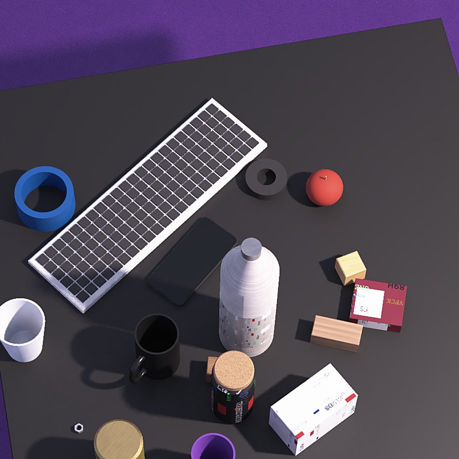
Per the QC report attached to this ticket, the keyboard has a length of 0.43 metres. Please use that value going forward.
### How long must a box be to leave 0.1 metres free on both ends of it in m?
0.63 metres

